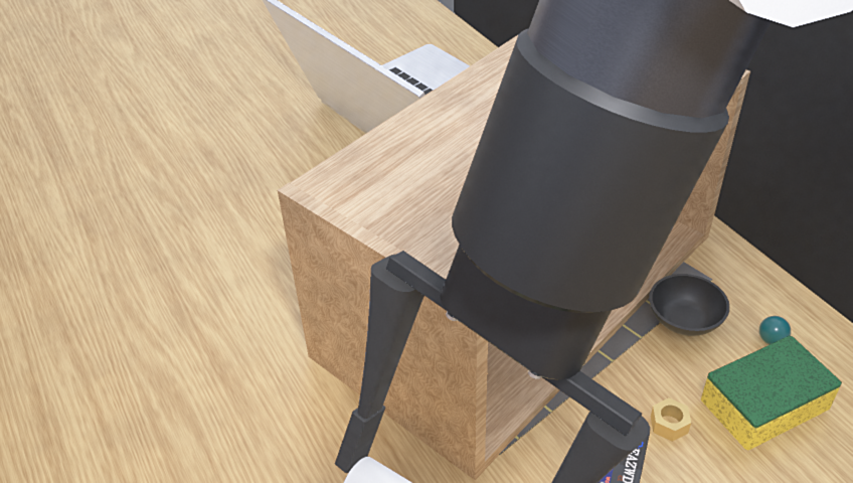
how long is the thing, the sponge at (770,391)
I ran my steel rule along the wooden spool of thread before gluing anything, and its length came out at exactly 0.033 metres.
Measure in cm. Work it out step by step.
Distance from the camera: about 81.8 cm
Edges: (717, 417), (822, 364)
Apparent size = sqrt((822 - 717)^2 + (417 - 364)^2) = 118 px
Focal length: about 880 px
Real size = distance from the camera * apparent size / focal length = 81.8 * 118 / 880 = 11.0 cm
